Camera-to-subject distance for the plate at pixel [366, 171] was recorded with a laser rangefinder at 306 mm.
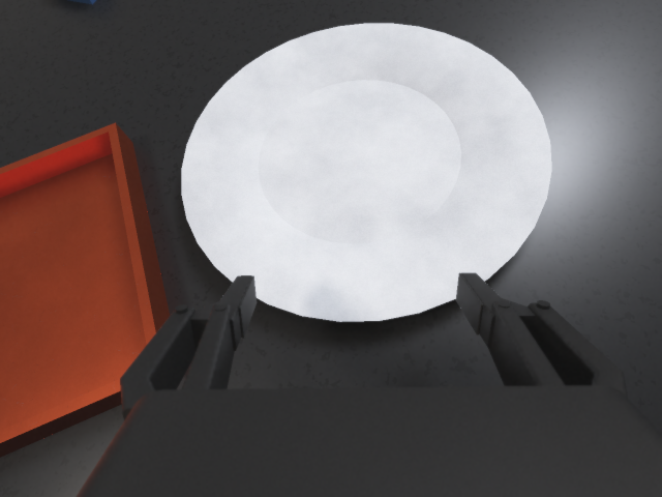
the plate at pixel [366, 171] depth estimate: 306 mm
